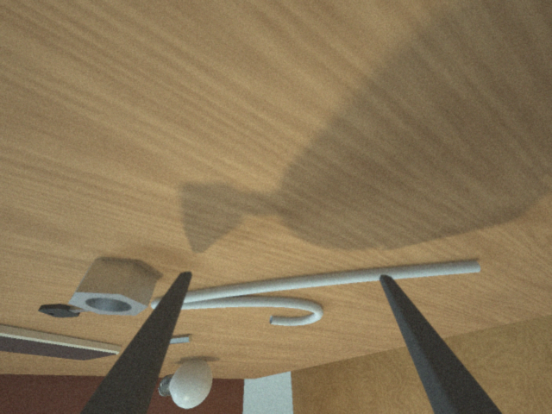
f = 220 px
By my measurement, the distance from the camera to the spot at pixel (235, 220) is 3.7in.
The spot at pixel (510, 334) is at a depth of 12.7in.
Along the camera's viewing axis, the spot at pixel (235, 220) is 3.7in out.
